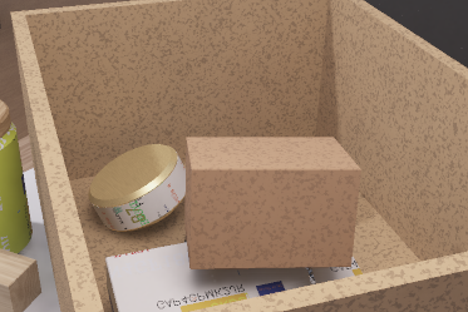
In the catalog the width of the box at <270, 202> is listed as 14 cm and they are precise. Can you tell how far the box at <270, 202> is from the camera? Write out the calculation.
Actual size = 14.0 cm (from the question)
Opposite edges: (186, 202), (356, 202)
Apparent size = 356 − 186 = 170 px
Focal length ≈ 700 px
Distance from the camera = focal length × actual size / apparent size = 700 × 14.0 / 170 = 57.6 cm
